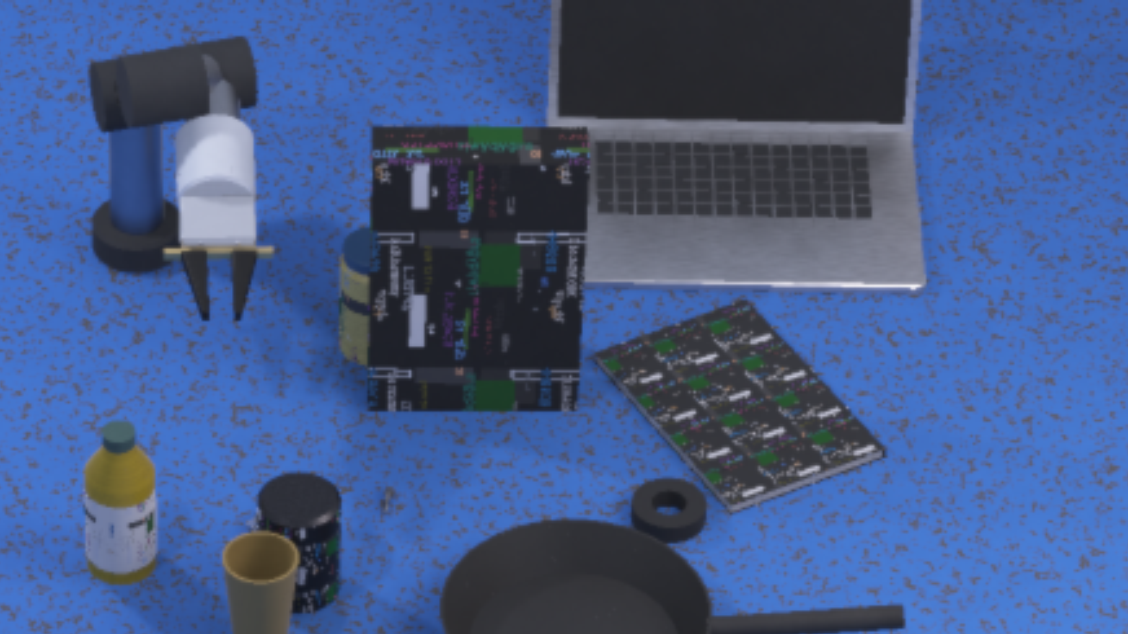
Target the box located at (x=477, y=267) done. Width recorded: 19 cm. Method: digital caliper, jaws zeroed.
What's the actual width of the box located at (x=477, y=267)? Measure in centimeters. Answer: 19 cm.
